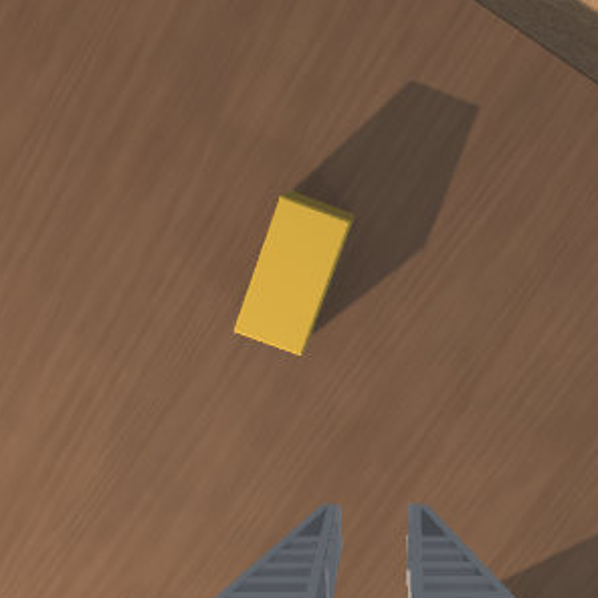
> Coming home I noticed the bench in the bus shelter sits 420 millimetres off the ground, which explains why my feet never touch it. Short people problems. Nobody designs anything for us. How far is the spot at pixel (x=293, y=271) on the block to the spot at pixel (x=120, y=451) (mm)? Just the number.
209
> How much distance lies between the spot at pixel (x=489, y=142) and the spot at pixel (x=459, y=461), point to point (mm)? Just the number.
237
